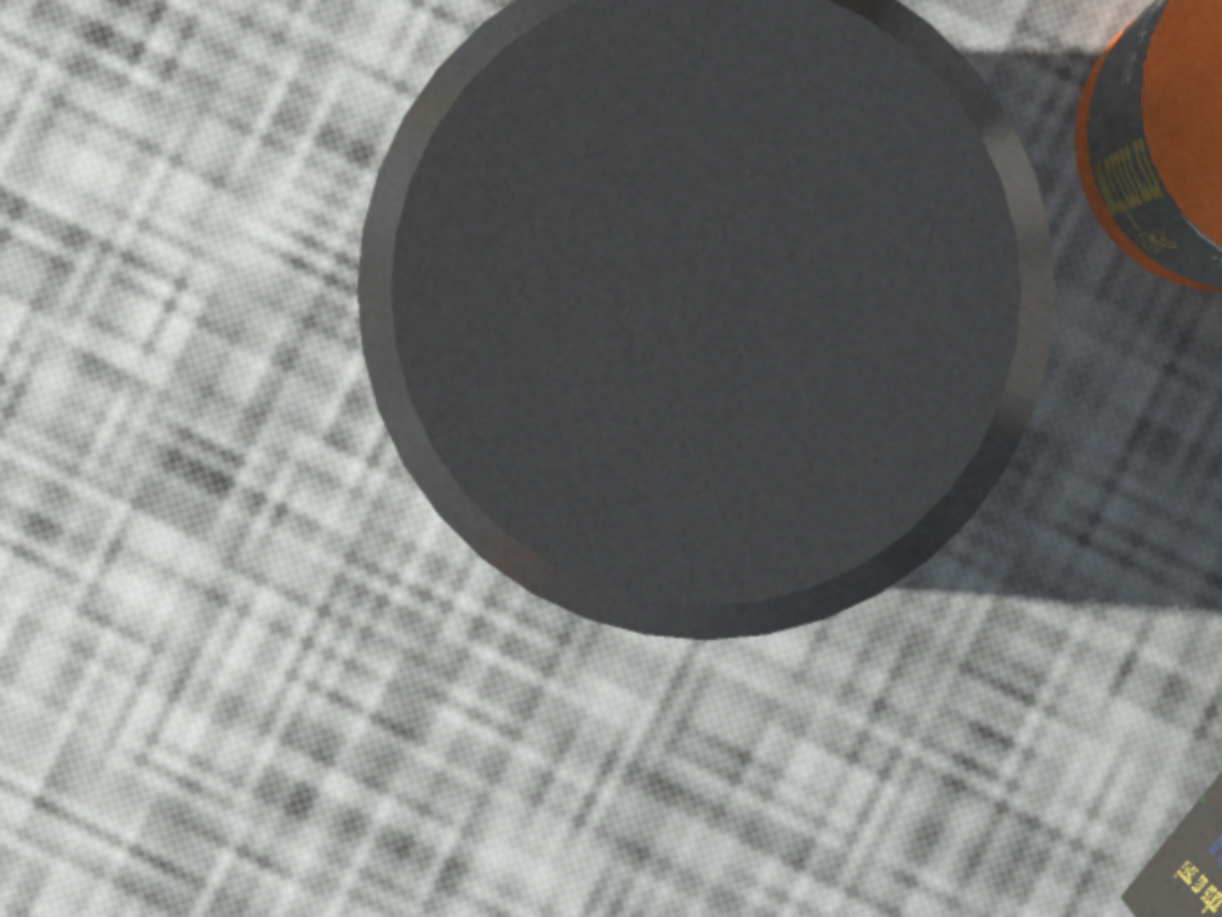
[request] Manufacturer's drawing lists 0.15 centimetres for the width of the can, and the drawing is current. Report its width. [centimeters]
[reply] It looks closer to 7.3 centimetres, so I'd double-check that 0.15 centimetres.
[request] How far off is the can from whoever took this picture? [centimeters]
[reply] The camera is 31 centimetres from the can.
